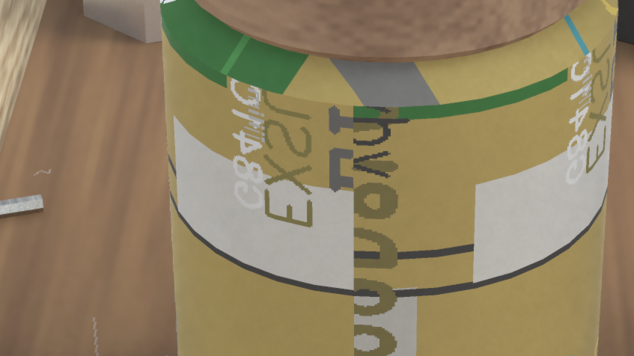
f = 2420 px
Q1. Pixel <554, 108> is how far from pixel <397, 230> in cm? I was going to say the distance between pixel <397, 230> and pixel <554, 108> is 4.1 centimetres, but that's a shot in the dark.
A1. 3.1

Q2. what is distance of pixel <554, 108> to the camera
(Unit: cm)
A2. 38.3

